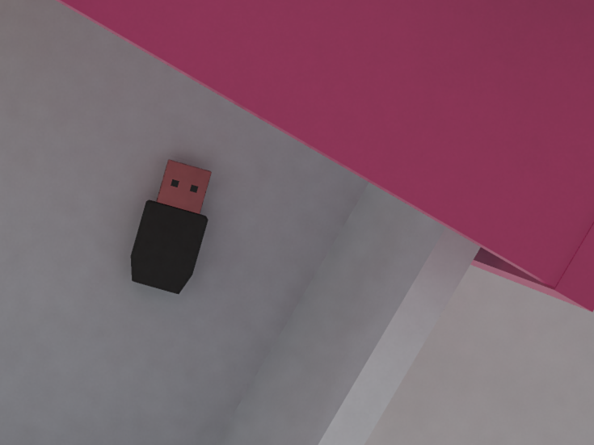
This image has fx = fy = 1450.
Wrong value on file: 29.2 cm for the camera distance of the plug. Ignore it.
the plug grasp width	1.7 cm
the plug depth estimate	38.3 cm
